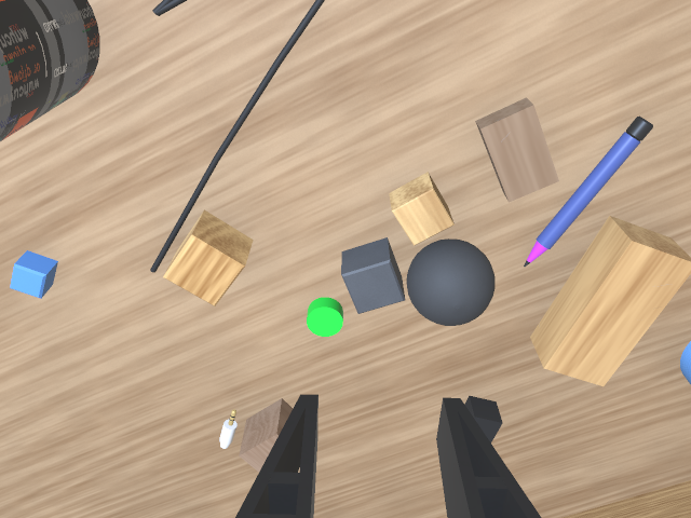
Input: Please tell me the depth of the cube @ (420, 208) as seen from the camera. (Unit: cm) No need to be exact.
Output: 32 centimetres
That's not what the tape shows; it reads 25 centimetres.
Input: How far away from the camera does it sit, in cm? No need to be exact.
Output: 25 centimetres
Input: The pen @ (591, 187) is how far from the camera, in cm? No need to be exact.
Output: 26 centimetres
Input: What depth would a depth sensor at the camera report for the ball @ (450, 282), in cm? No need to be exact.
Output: 25 centimetres
